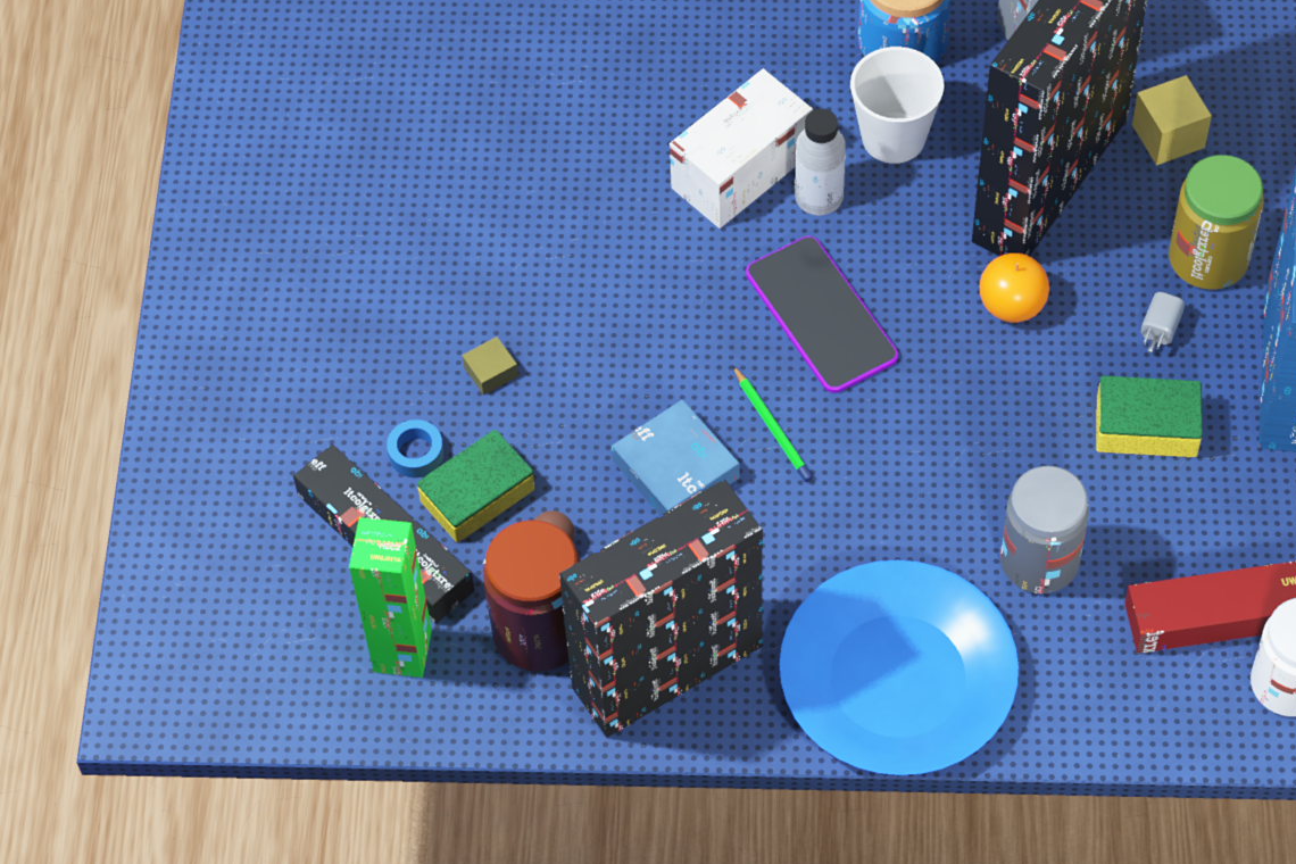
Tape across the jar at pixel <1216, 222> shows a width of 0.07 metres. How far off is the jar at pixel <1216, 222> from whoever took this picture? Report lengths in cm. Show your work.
True size = 7.0 cm, as given
Opposite edges: (1176, 212), (1256, 231)
Size in the image = √((1256 − 1176)² + (231 − 212)²) = 82 px
Focal length ≈ 3200 px
Distance from the camera = focal length × true size / size in the image = 3200 × 7.0 / 82 = 273.2 cm
